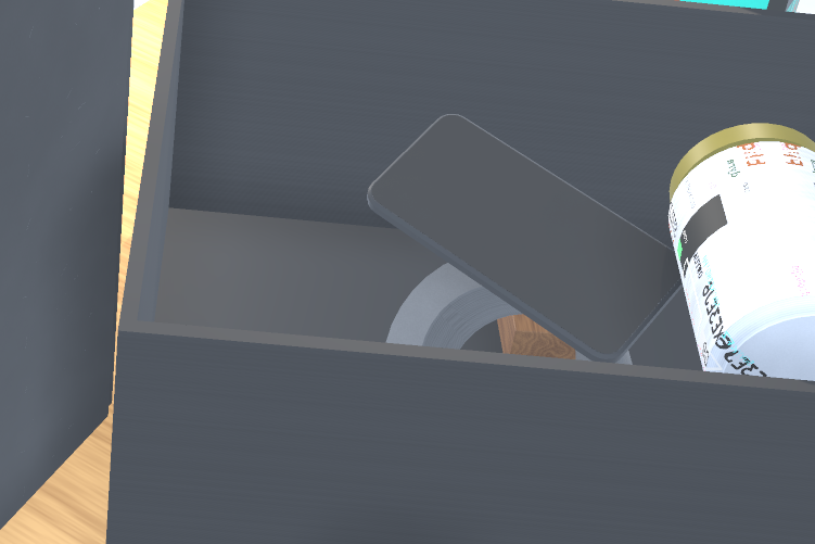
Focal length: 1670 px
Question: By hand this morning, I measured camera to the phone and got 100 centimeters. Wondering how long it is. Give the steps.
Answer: Distance from the camera ≈ 100.0 cm (from the question)
Endpoints: (405, 150), (653, 319)
Apparent size = sqrt((653 - 405)^2 + (319 - 150)^2) = 300 px
Real size = distance from the camera * apparent size / focal length = 100.0 * 300 / 1670 = 18.0 cm
